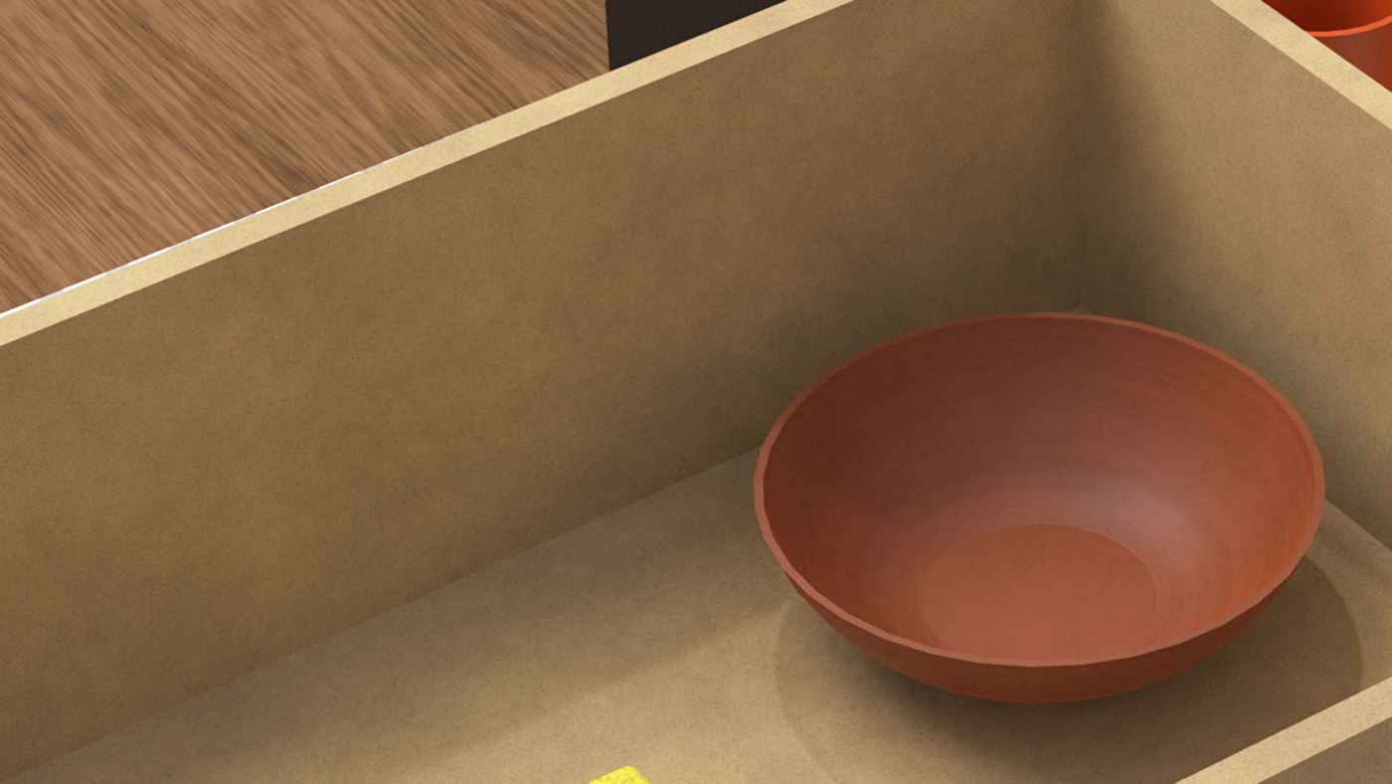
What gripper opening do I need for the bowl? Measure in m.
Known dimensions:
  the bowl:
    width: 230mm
0.23 m.
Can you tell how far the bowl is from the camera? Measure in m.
2.31 m.
